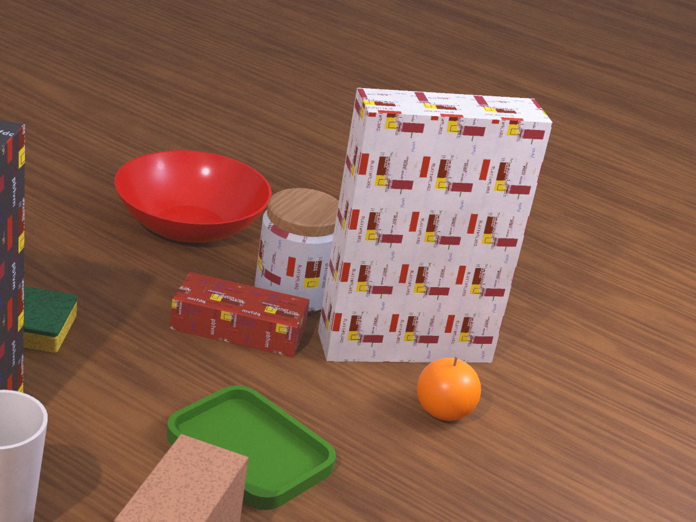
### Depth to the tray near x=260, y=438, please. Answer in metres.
The tray near x=260, y=438 sits about 1.086 m away.

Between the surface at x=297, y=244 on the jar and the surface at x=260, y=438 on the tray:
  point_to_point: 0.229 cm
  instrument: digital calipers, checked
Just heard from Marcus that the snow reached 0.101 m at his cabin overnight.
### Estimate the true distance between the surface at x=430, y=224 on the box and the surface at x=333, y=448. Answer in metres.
Somewhere around 0.235 m.

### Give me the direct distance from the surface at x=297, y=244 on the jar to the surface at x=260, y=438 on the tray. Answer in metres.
It looks closer to 0.229 m, so I'd double-check that 0.229 cm.

